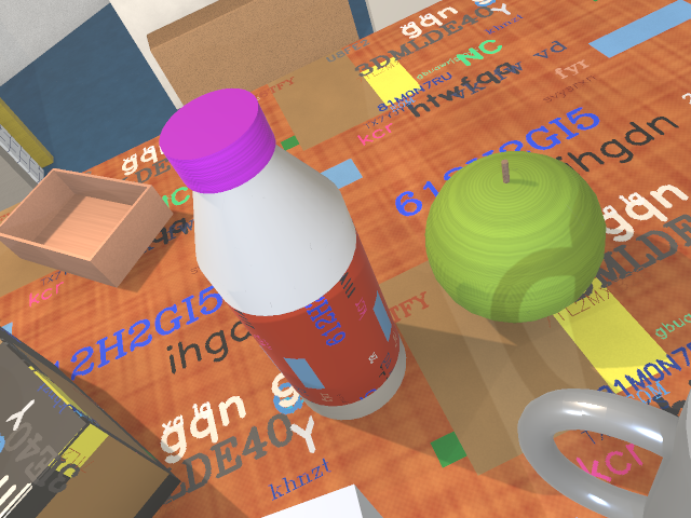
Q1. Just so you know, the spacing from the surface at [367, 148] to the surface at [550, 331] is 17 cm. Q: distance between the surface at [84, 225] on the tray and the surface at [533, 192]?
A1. 30.8 cm

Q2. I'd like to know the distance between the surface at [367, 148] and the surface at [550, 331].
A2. 17 cm

